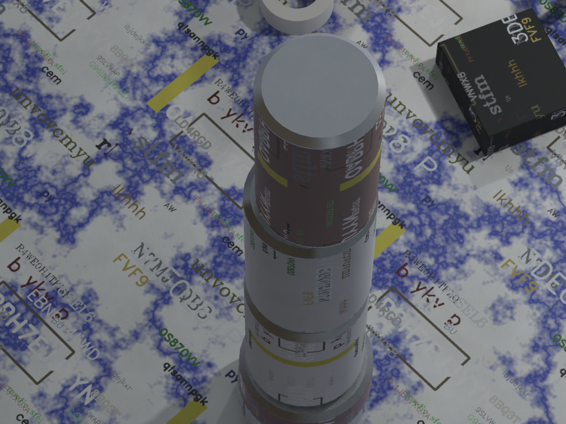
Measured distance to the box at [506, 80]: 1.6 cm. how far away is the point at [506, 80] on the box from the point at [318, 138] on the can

0.478 metres.

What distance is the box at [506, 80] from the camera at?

1.6 cm can't be right. It looks like about 1.554 metres.

